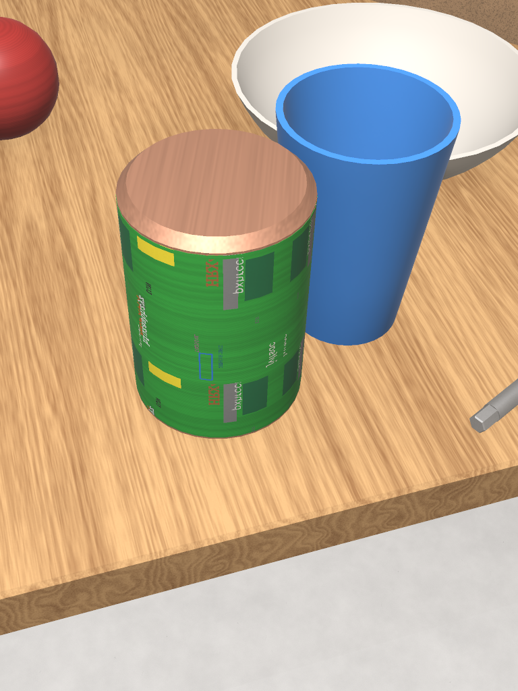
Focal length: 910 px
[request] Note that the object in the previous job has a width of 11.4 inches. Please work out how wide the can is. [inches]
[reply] about 2.8 inches
